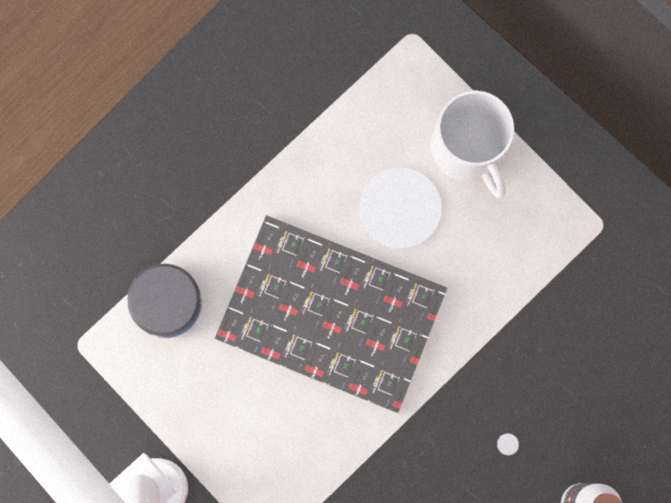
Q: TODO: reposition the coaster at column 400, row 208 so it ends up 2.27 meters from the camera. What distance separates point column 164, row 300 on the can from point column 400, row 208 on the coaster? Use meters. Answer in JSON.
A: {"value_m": 0.3}
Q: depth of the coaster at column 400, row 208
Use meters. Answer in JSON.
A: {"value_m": 1.76}
